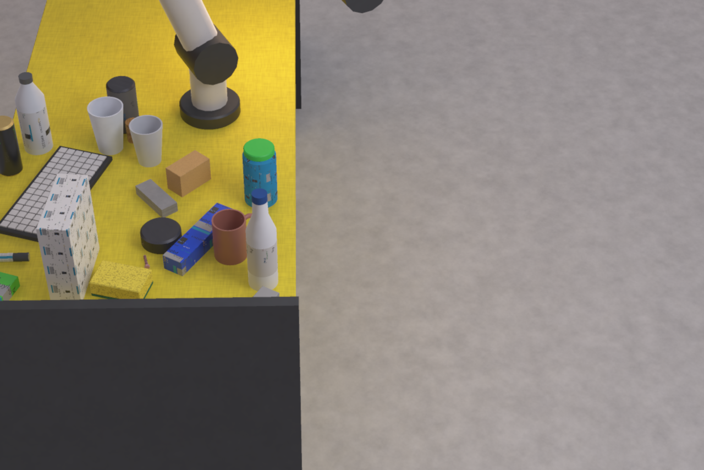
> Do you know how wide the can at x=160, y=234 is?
about 0.09 meters
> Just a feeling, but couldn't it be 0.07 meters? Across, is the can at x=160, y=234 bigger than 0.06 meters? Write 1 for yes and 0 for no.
1
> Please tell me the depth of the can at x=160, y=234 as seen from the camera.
about 2.56 meters
